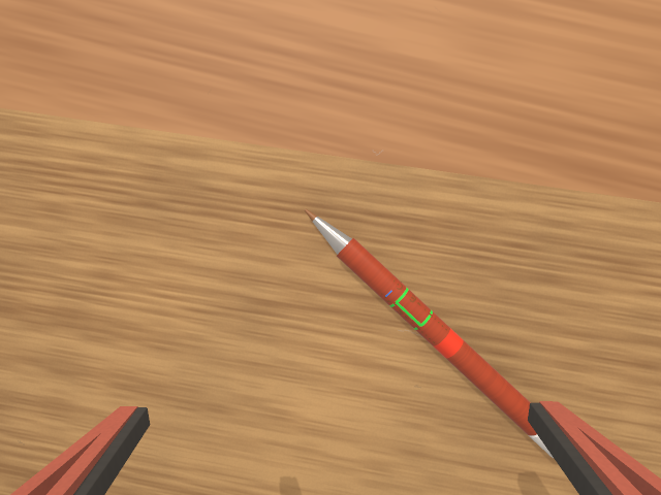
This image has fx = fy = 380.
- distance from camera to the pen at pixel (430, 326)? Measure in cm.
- 15.3 centimetres
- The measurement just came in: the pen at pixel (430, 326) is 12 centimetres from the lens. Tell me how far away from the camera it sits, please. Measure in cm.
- 12 centimetres
